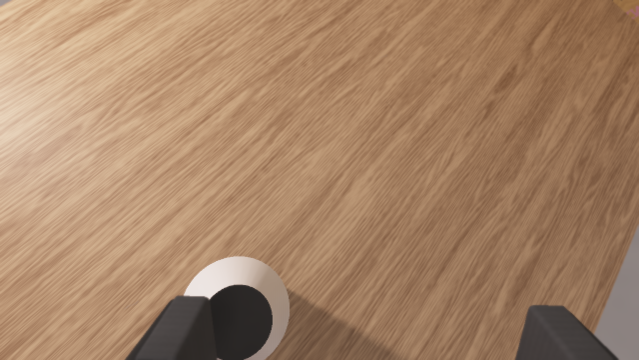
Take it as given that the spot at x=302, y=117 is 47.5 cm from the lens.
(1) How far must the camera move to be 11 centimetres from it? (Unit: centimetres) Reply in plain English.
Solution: Going by the figure you gave, it's 36.5 centimetres.
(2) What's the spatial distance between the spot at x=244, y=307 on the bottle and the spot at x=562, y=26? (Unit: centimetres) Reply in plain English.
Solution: I get 78.7 centimetres.
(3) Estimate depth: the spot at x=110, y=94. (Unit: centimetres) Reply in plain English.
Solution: Depth: 42.2 centimetres.
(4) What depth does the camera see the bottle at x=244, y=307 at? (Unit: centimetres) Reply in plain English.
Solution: 19.1 centimetres.
